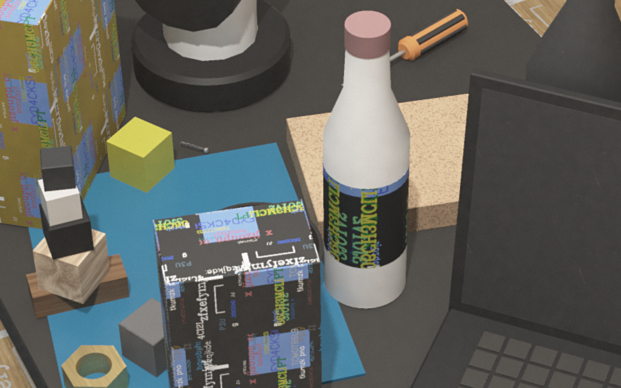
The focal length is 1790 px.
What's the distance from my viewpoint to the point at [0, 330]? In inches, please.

85.1 in

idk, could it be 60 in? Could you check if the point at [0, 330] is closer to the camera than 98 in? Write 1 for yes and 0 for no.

1

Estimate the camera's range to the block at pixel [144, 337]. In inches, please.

48.2 in

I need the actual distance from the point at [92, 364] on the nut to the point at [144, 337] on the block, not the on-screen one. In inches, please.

1.8 in

